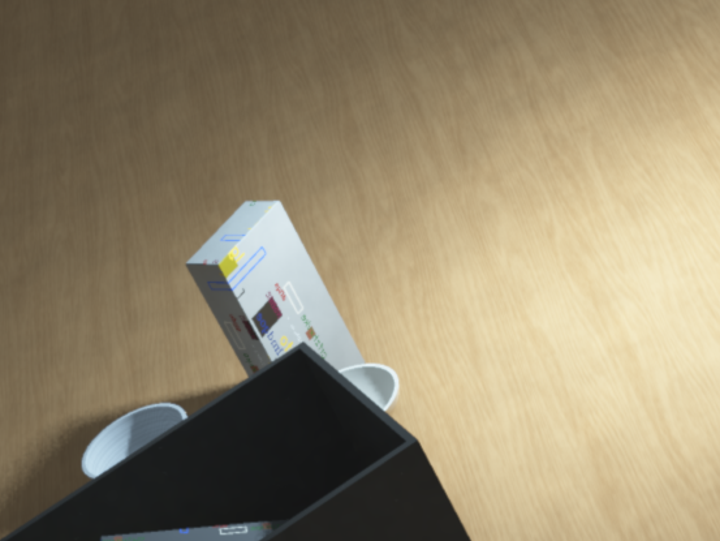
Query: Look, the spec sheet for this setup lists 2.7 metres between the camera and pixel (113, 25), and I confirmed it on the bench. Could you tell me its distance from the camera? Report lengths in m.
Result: The answer is 2.7 metres.
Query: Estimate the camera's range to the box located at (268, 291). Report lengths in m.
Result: Depth: 1.8 metres.
